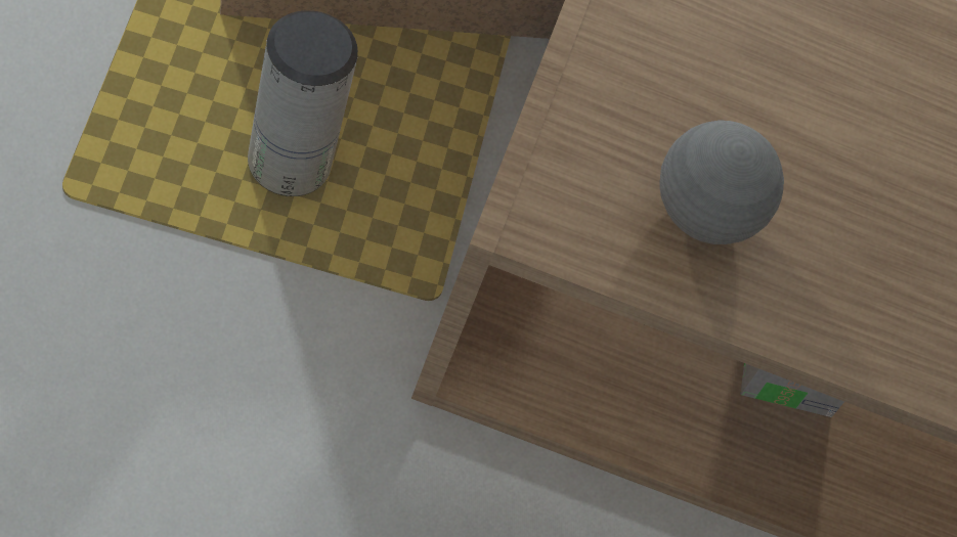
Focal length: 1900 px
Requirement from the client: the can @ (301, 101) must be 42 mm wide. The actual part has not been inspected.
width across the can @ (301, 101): 51 mm.
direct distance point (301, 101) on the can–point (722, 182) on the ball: 274 mm.
